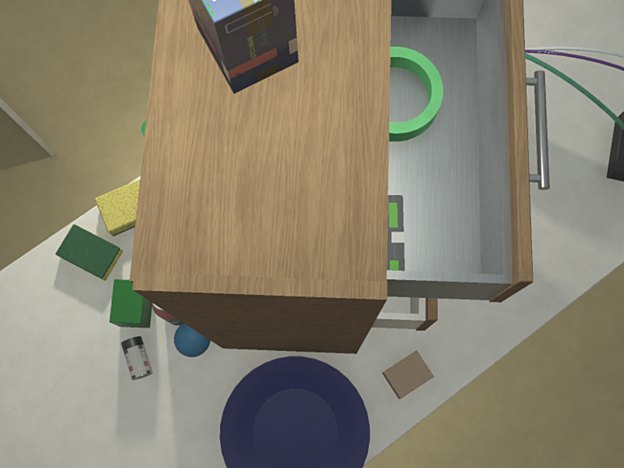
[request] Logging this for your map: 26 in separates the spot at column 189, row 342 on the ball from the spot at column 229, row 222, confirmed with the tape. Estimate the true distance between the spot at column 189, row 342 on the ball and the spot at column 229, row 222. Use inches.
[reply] The answer is 26 in.
